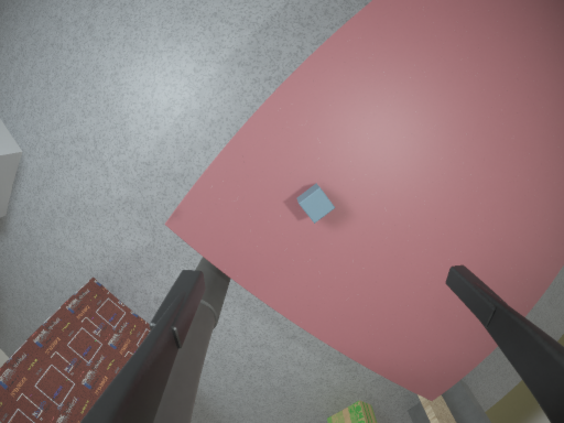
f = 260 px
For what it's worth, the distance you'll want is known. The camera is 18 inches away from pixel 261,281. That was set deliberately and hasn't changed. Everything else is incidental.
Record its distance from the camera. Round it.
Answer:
18 inches
